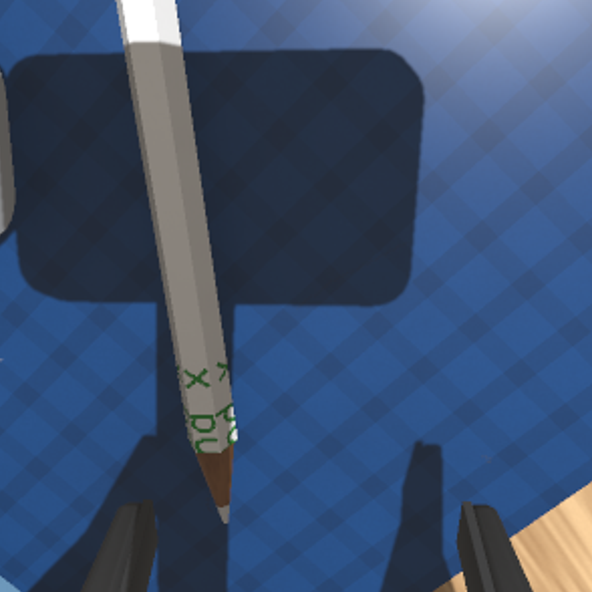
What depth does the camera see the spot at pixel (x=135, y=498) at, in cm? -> 16.7
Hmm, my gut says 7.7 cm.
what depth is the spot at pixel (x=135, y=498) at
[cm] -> 16.7
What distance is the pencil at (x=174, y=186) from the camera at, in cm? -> 12.7
